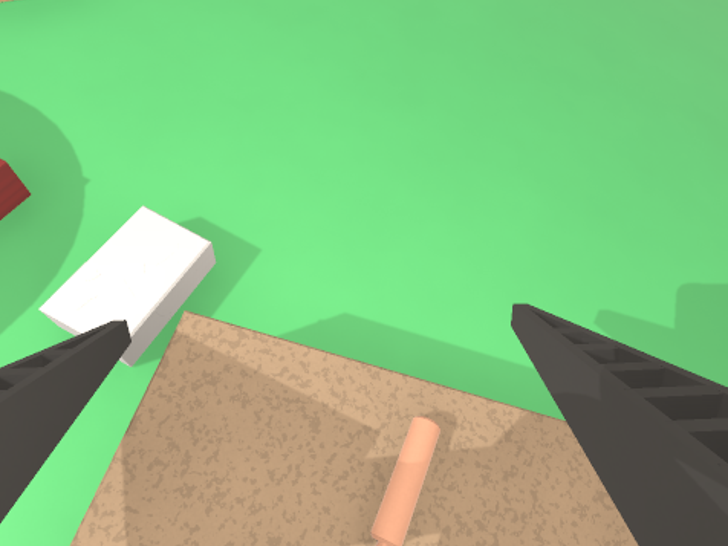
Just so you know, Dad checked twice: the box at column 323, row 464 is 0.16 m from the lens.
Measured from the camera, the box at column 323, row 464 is 0.16 m away.
